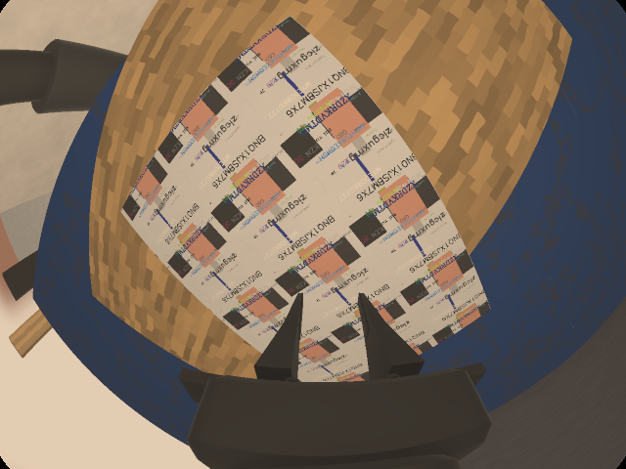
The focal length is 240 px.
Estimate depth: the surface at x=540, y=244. 15.5 cm
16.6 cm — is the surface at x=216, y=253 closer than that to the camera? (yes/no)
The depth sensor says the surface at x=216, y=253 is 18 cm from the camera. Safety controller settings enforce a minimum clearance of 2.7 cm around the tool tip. no
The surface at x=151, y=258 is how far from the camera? 18.8 cm
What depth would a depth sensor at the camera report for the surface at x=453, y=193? 15 cm
